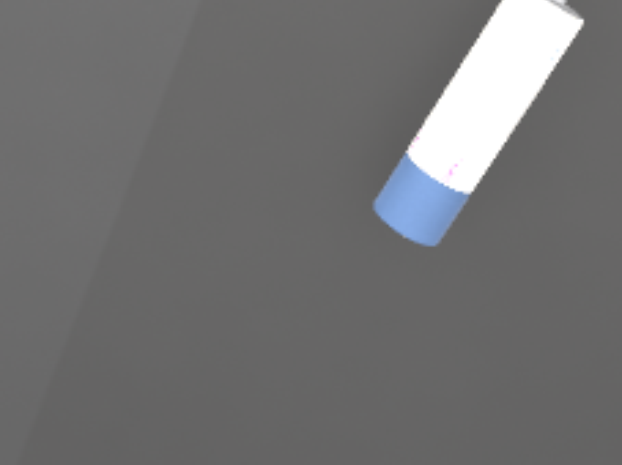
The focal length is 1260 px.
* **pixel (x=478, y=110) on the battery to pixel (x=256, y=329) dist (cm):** 6.6
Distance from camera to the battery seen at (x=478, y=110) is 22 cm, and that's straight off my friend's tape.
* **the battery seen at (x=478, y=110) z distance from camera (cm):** 22
